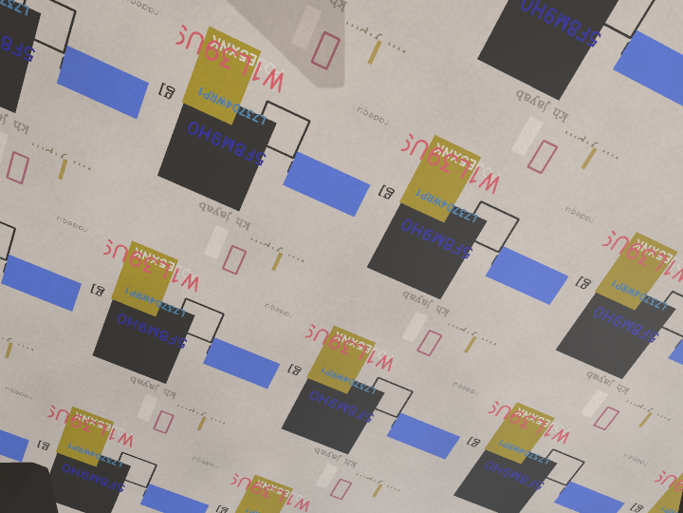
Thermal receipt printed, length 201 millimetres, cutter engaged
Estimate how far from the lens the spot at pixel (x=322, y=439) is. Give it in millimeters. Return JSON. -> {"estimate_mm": 164}
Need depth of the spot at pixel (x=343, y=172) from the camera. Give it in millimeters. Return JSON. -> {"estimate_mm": 136}
